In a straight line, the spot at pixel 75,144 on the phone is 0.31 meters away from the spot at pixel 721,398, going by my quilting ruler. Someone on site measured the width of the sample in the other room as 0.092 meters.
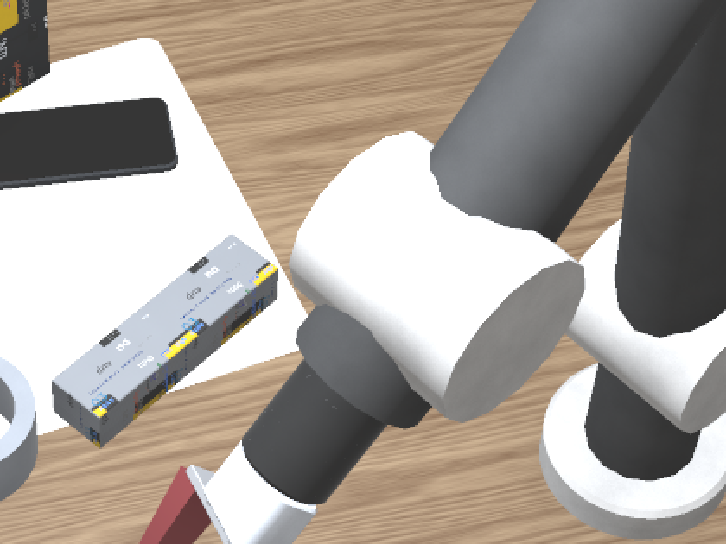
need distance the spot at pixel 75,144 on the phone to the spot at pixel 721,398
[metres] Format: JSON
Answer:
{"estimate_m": 0.31}
